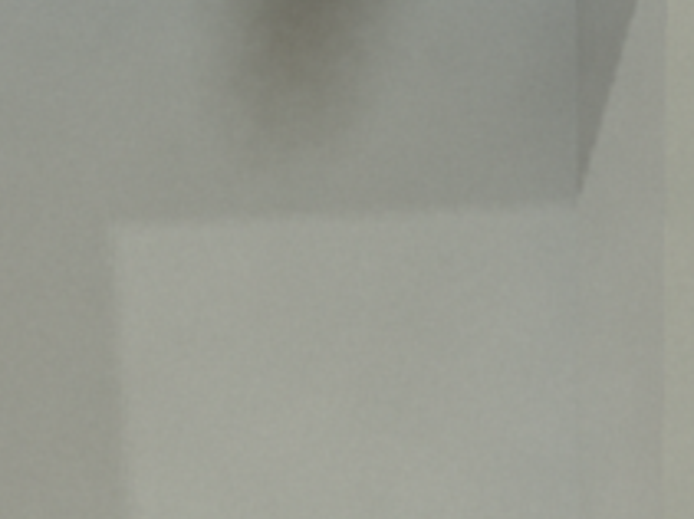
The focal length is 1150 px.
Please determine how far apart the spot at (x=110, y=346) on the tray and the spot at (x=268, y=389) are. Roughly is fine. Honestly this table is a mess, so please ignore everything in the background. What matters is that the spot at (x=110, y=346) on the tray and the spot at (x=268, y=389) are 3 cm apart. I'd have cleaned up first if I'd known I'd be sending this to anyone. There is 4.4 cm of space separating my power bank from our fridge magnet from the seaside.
Using the given value, 3 cm.

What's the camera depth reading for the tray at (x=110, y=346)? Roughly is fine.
It's 21 cm away.

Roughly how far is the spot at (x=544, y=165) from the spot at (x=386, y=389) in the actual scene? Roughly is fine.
I get 5 cm.

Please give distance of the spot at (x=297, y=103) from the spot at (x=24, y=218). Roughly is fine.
Straight line: 5 cm.

